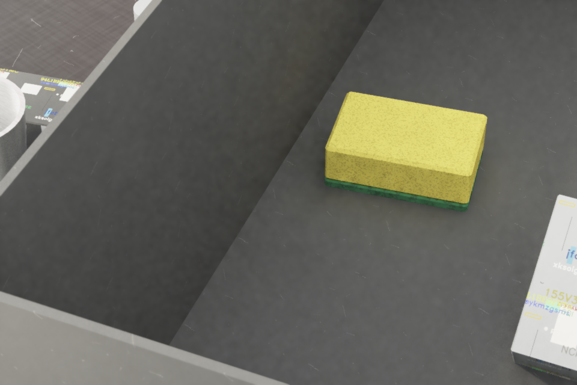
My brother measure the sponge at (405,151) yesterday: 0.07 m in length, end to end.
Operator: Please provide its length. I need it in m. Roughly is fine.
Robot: 0.07
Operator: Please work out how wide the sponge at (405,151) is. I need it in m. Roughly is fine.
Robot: 0.05
